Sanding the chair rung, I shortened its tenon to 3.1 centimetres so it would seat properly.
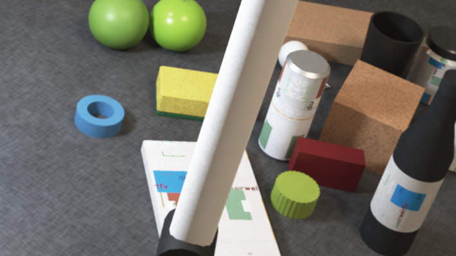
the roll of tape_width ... 5.4 centimetres
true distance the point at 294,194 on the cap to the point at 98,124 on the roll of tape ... 23.8 centimetres
